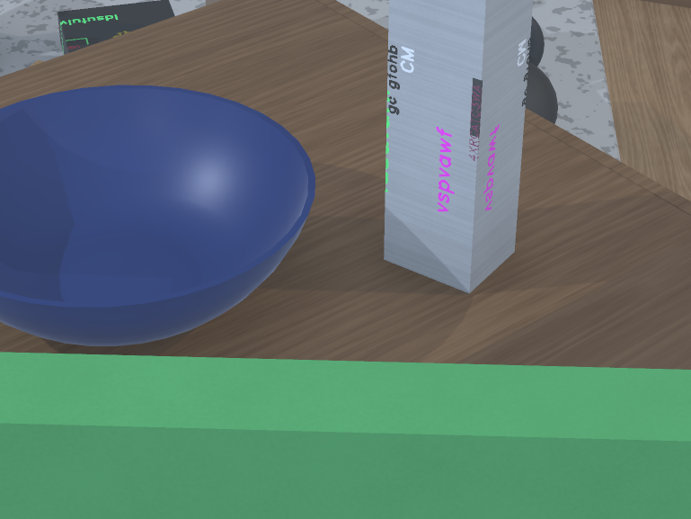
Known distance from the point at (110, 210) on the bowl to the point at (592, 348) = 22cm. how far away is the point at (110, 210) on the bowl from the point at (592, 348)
I'll go with the given 22cm.

